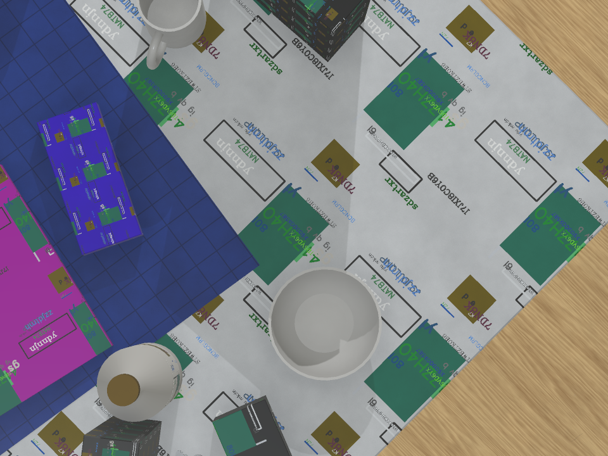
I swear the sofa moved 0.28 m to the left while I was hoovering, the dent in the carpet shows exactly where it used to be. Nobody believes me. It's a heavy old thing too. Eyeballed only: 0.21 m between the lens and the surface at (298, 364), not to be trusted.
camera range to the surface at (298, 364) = 1.76 m.
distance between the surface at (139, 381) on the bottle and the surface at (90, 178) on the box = 0.34 m.
